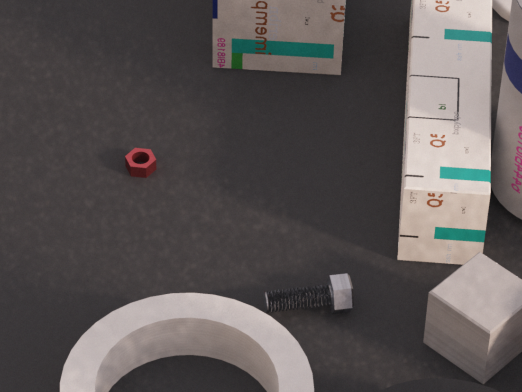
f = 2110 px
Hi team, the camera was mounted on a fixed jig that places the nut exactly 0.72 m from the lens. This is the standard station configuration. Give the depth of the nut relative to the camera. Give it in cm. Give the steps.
Distance from the camera ≈ 72.0 cm, as given
So the depth is 72.0 cm.
